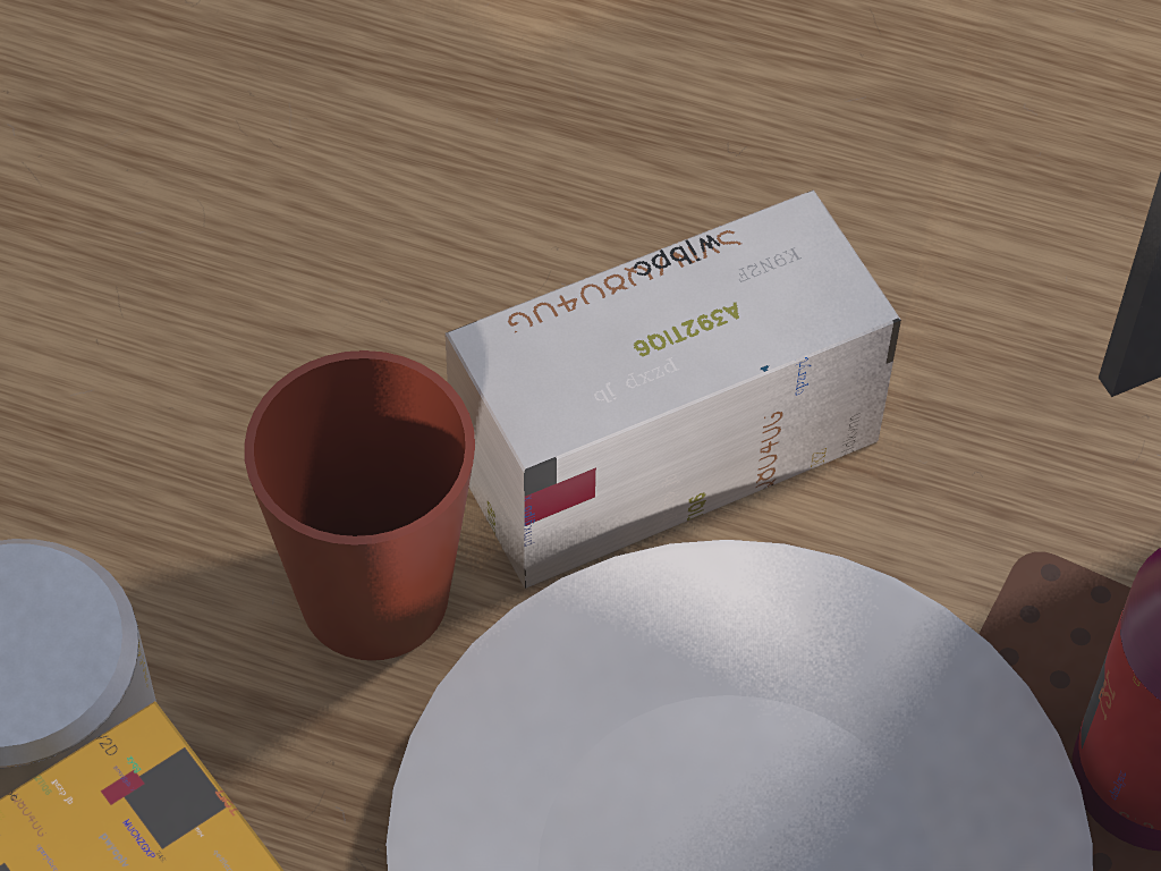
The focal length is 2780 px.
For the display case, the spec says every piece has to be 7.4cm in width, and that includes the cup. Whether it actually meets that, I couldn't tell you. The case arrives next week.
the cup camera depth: 91.6cm.
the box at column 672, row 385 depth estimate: 88.8cm.
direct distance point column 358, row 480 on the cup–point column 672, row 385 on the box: 11.1cm.
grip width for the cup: 6.6cm.
